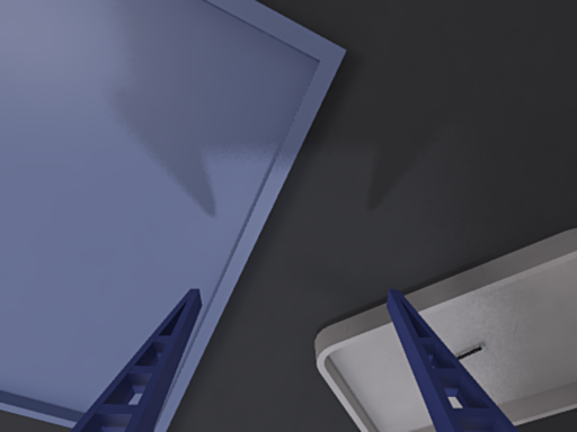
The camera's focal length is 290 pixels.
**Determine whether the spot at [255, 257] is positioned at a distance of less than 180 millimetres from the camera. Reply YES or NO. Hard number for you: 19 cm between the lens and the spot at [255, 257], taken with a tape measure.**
NO

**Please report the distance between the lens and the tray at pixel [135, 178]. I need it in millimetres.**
166 millimetres

